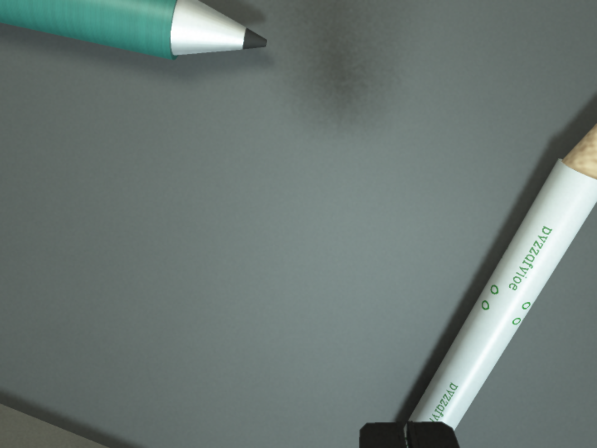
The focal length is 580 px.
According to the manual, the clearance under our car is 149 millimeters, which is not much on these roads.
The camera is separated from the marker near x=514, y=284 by 153 millimeters.
